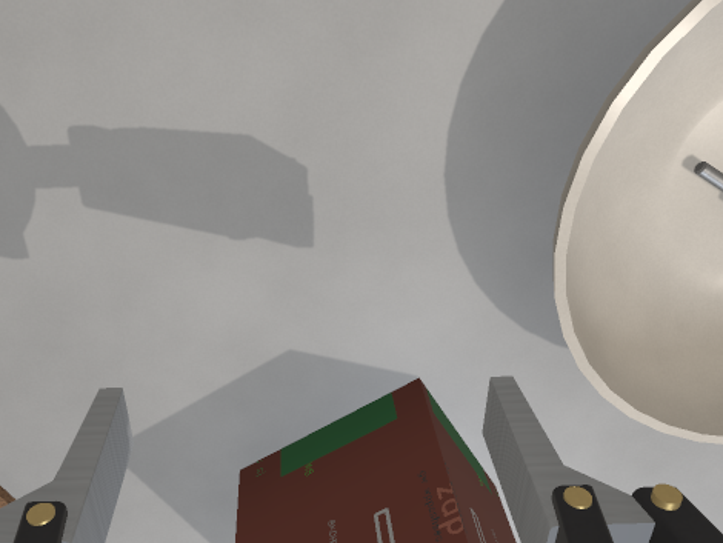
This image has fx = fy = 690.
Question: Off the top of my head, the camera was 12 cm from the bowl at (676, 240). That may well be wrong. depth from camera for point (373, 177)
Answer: About 20.2 cm

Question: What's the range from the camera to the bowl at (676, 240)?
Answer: About 21.8 cm

